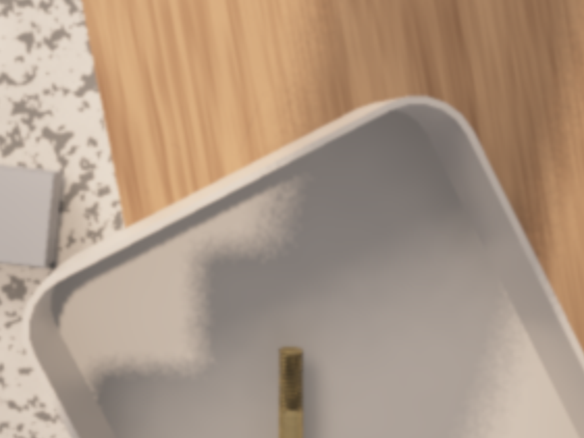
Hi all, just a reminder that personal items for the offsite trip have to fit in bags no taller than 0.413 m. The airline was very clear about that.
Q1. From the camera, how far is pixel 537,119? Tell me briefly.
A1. Roughly 0.36 m.

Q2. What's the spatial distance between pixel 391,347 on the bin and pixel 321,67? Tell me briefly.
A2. About 0.116 m apart.

